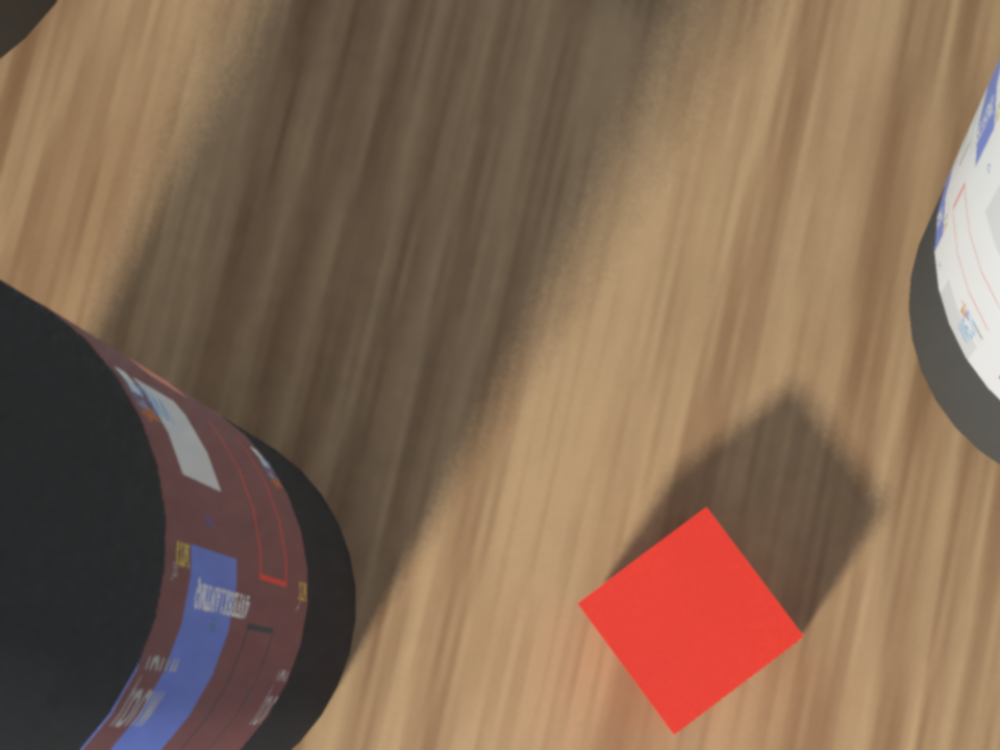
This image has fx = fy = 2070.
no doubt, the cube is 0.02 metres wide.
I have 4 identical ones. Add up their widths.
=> 0.08 metres
